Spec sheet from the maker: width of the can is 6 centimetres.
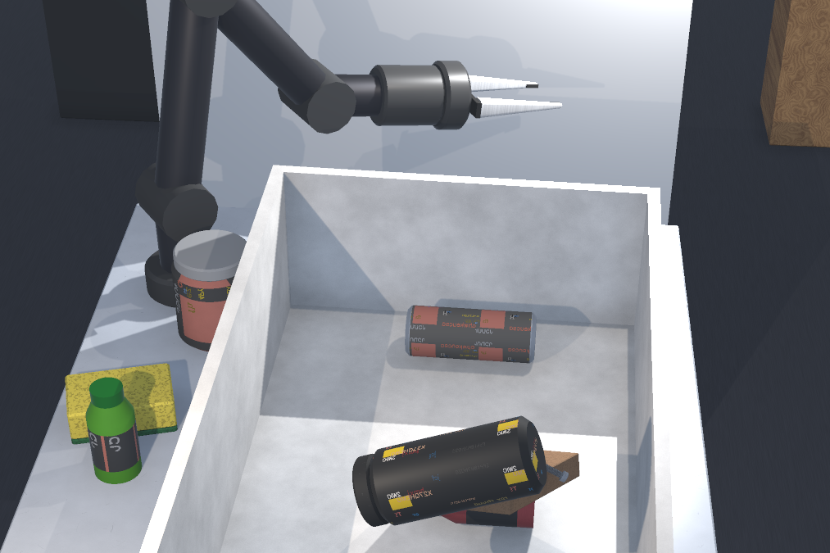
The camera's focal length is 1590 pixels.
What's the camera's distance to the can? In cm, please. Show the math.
Physical size ≈ 6.0 cm (given)
Opposite edges: (468, 359), (472, 308)
Size in pixels = √((472 − 468)² + (359 − 308)²) = 51 px
Depth = focal length × physical size ÷ size in pixels = 1590 × 6.0 ÷ 51 = 187.1 cm
